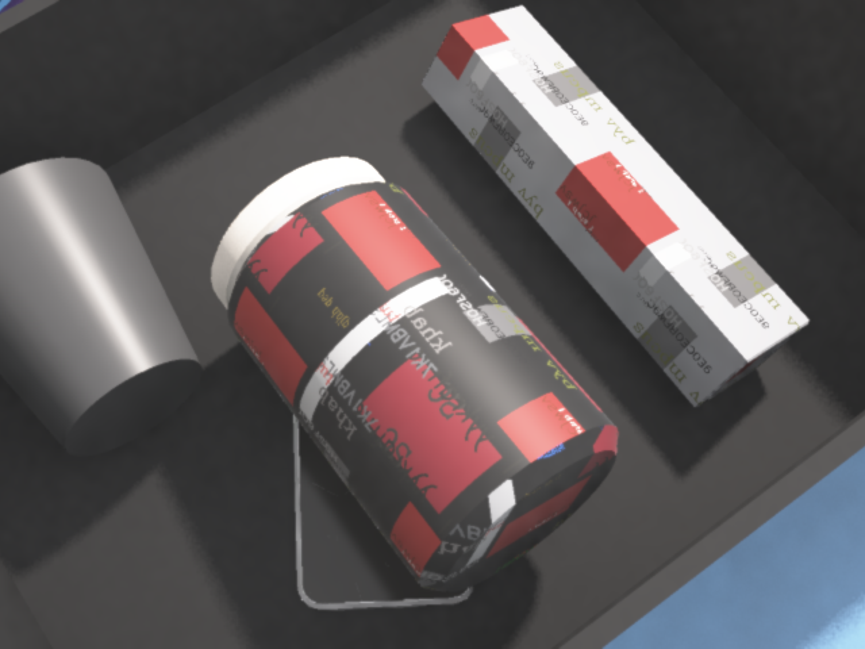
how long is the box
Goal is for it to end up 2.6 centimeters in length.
~19.1 centimeters
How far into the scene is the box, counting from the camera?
~46.1 centimeters
